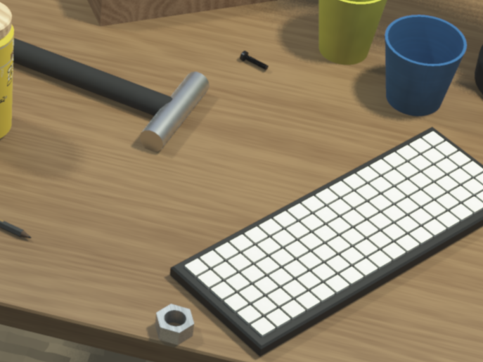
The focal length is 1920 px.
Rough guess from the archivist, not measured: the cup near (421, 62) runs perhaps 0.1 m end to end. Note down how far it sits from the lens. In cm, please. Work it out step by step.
True size ≈ 10.6 cm
Edge pixels: (426, 15), (426, 114)
Size in pixels = 114 - 15 = 99 px
Depth = focal length * true size / size in pixels = 1920 * 10.6 / 99 = 205.6 cm
